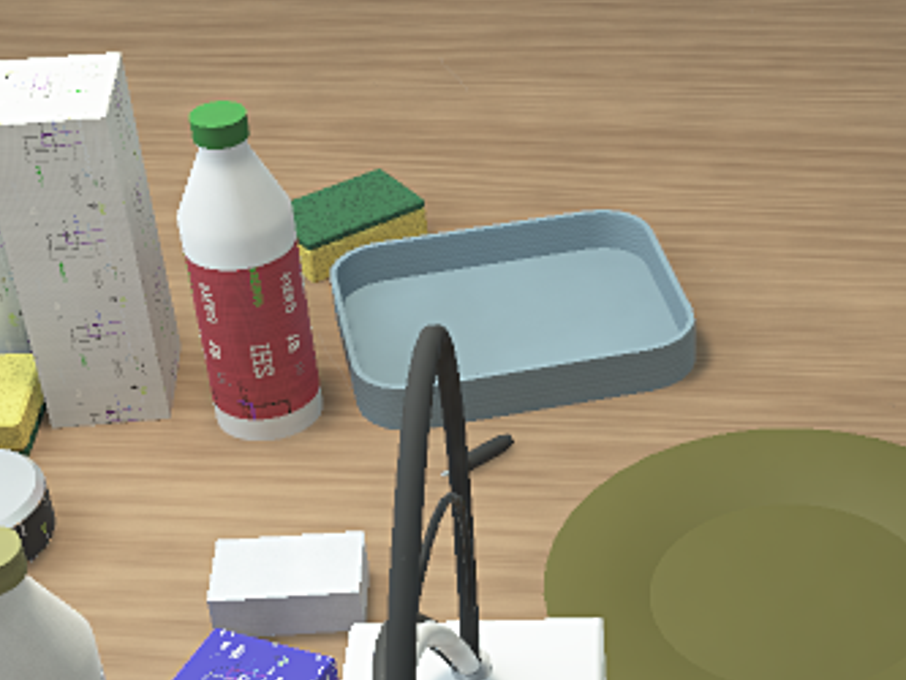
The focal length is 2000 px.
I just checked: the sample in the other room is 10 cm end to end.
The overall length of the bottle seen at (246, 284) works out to 19.7 cm.
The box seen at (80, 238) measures 8.1 cm across.
